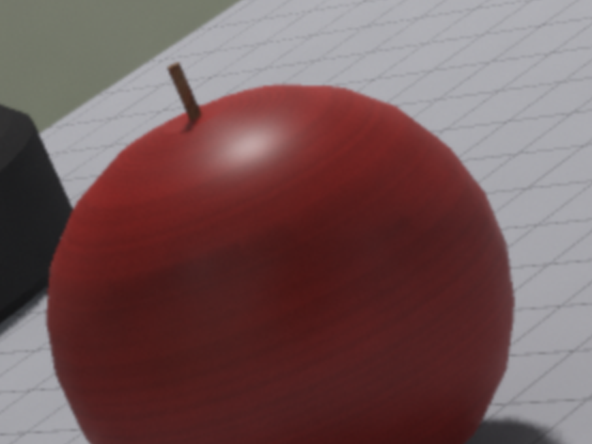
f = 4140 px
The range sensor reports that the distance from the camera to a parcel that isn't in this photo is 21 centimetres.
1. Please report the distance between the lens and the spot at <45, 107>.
370.1 centimetres.
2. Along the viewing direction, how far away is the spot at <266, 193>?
70.3 centimetres.
